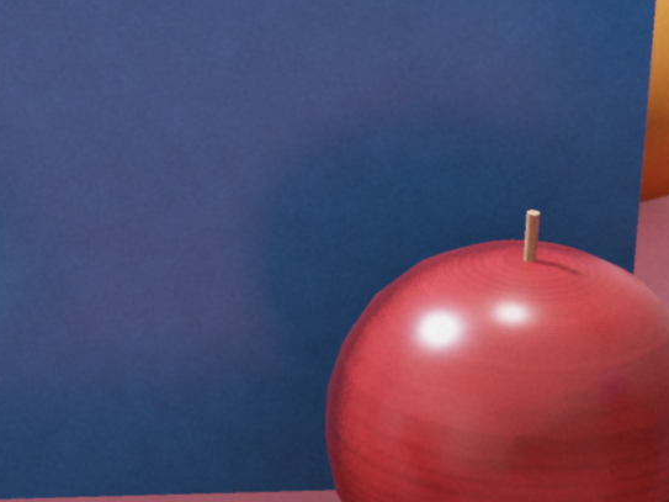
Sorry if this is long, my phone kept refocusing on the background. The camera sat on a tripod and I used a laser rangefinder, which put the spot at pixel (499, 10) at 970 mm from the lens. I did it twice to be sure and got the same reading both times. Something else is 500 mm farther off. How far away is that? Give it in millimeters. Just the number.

1470

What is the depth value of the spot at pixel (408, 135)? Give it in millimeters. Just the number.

978

